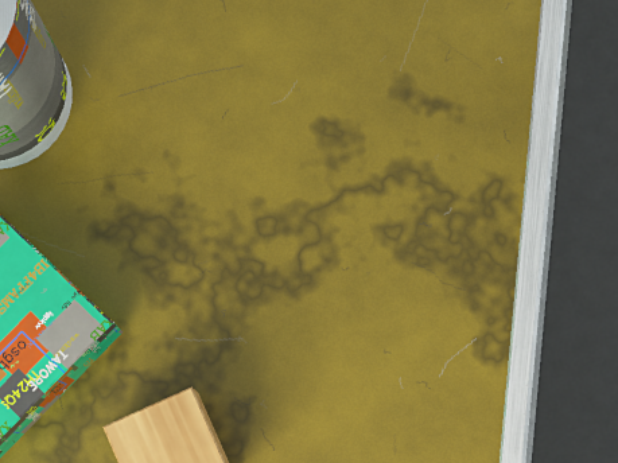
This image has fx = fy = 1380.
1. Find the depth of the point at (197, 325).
about 628 mm
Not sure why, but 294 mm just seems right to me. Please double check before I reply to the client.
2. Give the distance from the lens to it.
about 628 mm
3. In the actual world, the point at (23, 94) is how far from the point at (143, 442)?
about 152 mm
